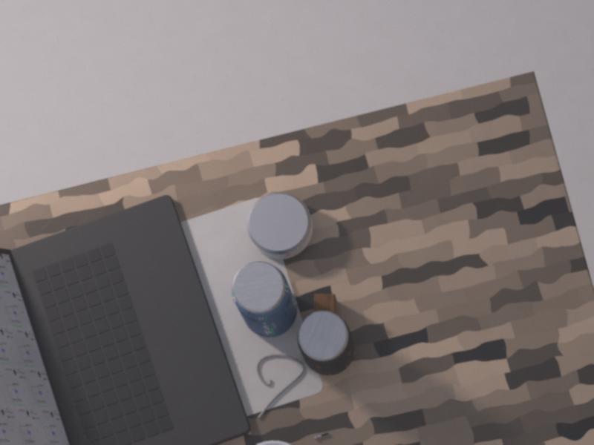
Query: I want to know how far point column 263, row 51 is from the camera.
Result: 4.07 meters or so.
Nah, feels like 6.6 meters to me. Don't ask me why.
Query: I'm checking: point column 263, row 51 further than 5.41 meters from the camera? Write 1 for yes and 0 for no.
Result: 0
